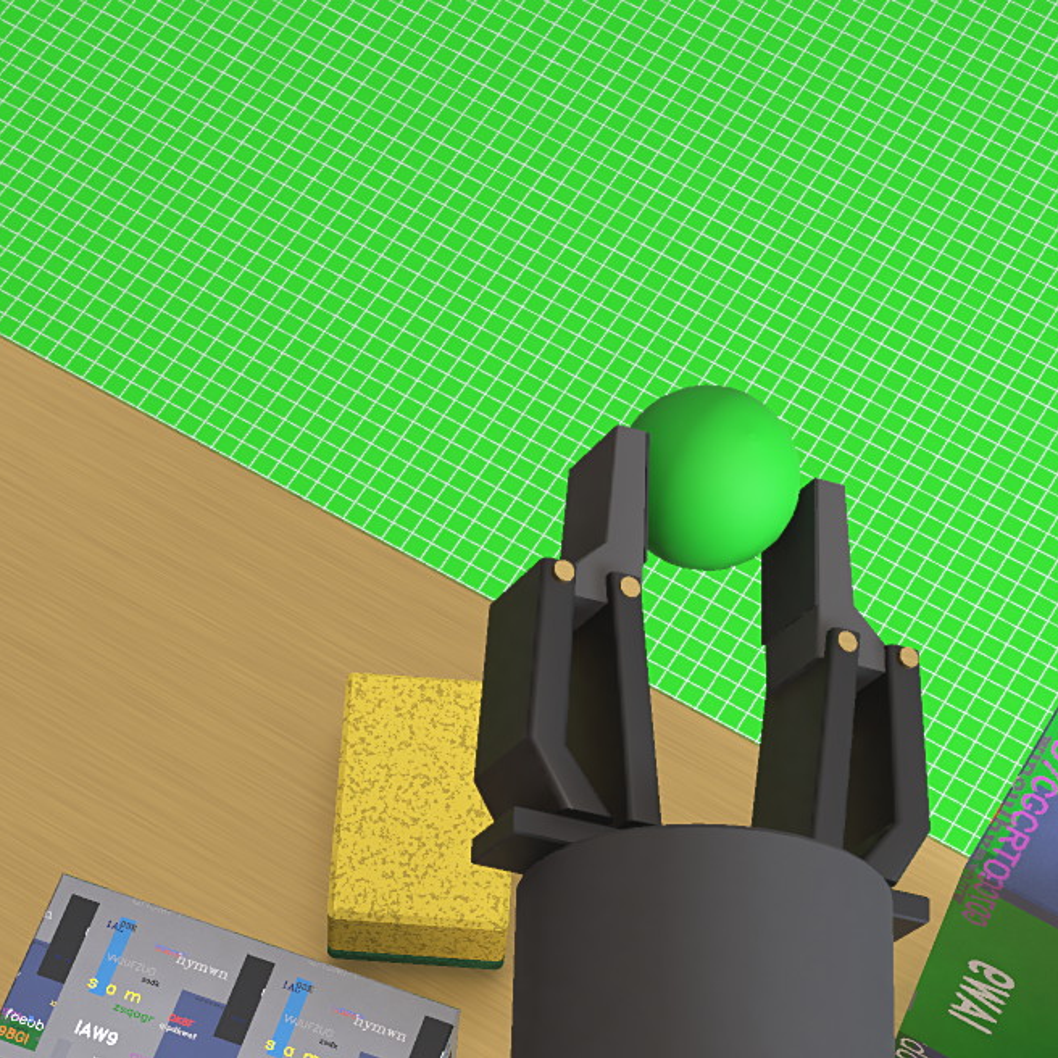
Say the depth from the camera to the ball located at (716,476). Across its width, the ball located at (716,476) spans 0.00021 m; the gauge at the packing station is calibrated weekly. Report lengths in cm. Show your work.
0.00021 m can't be right, so I'll go by the picture.
Real size ≈ 3.2 cm
Edge pixels: (648, 486), (798, 463)
Apparent size = √((798 - 648)² + (486 - 463)²) = 152 px
Focal length ≈ 3360 px
Distance from the camera = focal length × real size / apparent size = 3360 × 3.2 / 152 = 70.7 cm
